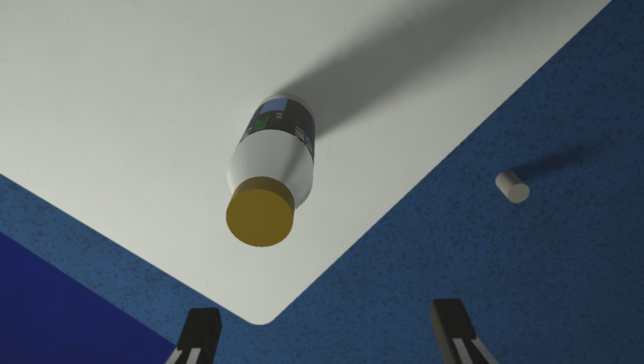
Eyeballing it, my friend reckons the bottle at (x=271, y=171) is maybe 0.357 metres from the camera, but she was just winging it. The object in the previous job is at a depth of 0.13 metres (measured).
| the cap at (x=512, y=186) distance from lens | 0.306 metres |
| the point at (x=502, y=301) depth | 0.384 metres |
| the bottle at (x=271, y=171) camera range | 0.196 metres |
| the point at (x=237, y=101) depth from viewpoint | 0.302 metres |
